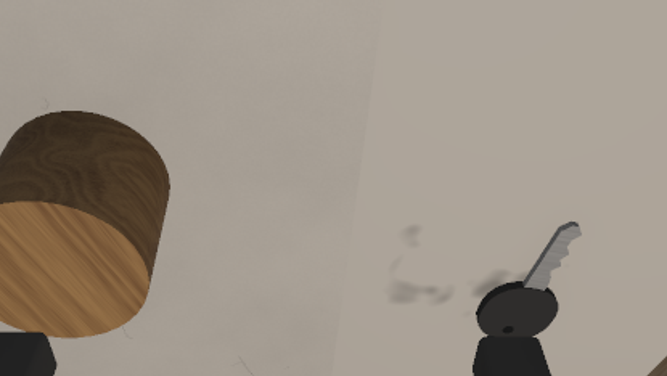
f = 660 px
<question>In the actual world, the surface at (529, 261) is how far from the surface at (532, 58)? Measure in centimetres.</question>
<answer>approximately 7.5 centimeters</answer>
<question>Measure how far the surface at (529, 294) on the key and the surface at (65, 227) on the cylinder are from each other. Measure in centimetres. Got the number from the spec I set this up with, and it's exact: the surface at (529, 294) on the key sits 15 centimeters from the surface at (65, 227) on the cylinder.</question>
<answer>15 centimeters</answer>
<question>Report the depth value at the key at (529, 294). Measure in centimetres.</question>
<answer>approximately 22.5 centimeters</answer>
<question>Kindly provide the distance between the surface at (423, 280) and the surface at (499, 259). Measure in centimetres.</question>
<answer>approximately 2.5 centimeters</answer>
